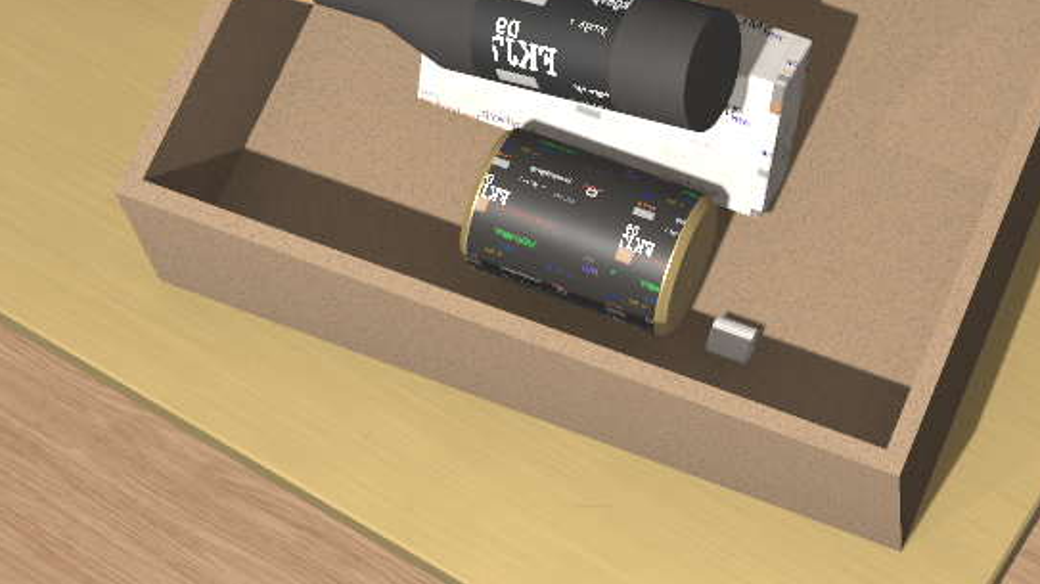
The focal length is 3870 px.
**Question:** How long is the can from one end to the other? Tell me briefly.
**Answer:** My estimate is 0.12 meters.

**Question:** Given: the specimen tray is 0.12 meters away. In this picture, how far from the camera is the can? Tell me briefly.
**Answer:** The camera is 1.88 meters from the can.

